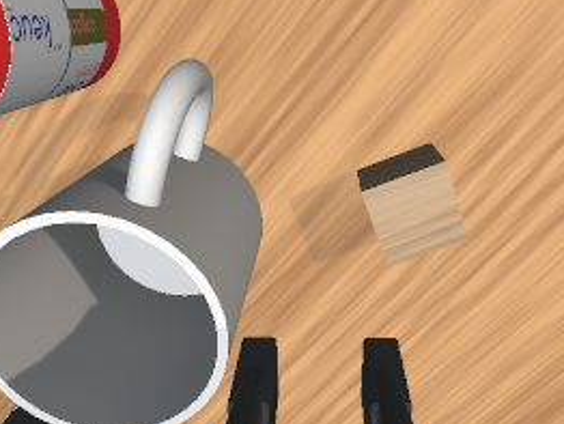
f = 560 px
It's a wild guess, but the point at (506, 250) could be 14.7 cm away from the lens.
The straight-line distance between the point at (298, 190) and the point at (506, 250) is 9.6 cm.
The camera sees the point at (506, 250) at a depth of 24.2 cm.
